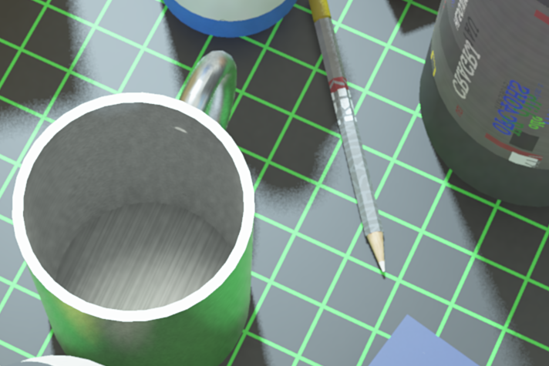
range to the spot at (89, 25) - 64.2 centimeters.
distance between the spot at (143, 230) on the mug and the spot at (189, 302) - 11.4 centimeters.
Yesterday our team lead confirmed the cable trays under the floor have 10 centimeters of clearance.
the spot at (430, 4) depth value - 64.9 centimeters.
